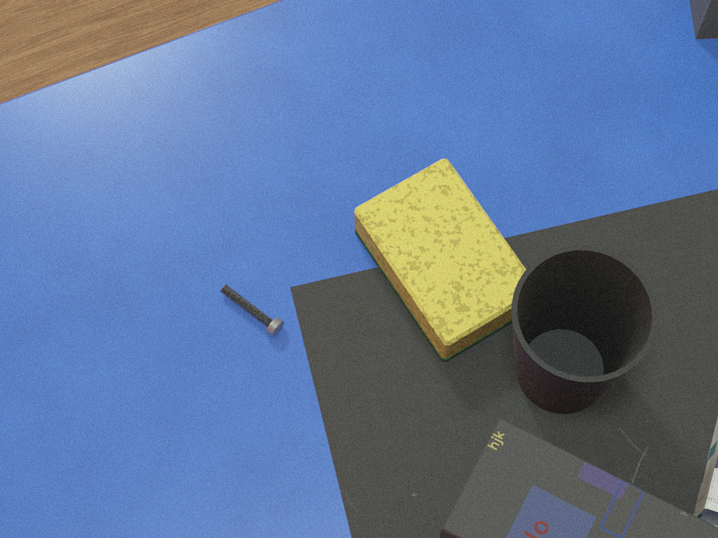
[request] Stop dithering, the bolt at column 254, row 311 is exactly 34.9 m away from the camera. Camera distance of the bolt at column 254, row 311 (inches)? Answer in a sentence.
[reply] Roughly 34.9 in. The 34.9 m figure must have the wrong number or unit.
